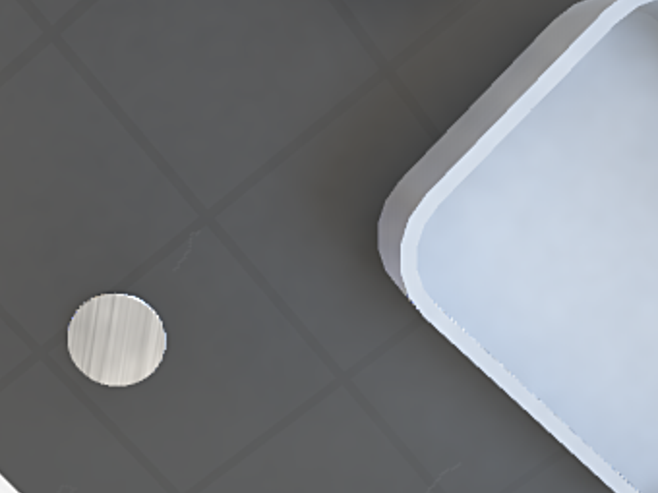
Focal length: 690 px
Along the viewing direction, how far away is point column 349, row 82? 16 cm
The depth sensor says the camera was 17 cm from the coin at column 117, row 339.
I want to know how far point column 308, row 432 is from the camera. 18 cm
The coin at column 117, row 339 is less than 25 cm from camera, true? yep
